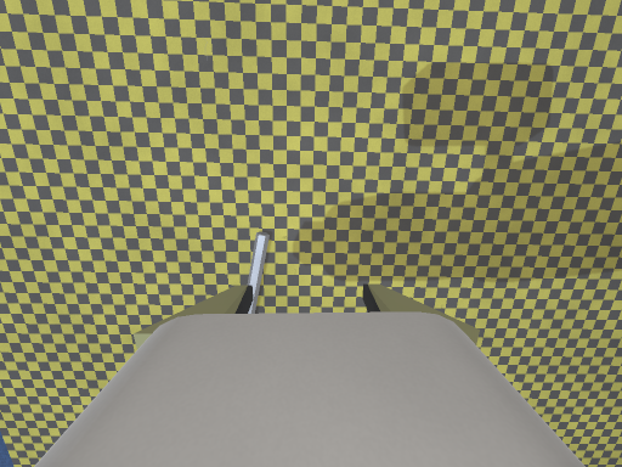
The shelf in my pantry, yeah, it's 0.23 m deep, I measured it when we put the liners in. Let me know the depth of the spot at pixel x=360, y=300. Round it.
Roughly 0.19 m.
